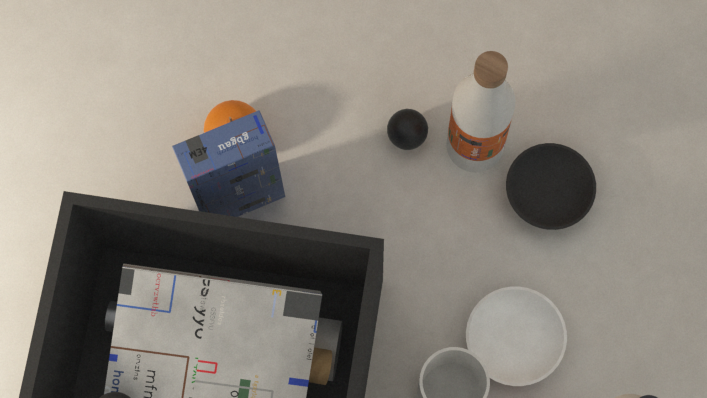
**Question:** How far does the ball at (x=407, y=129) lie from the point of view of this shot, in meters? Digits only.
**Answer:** 1.6

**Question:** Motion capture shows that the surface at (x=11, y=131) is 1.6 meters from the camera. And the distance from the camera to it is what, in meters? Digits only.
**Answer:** 1.6

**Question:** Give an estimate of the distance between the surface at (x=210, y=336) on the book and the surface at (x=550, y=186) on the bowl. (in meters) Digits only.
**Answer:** 0.4

